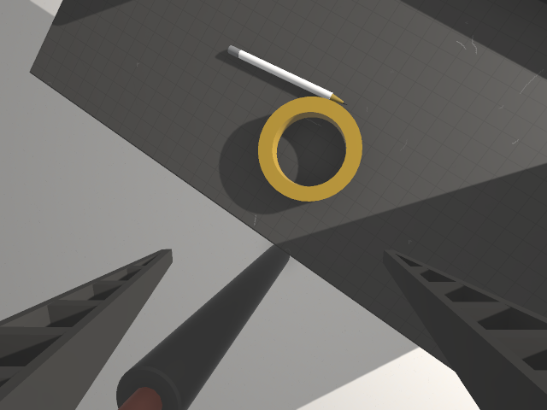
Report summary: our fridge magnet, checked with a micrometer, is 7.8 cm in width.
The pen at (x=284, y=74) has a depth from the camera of 33.7 cm.
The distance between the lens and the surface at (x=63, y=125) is 137.9 cm.
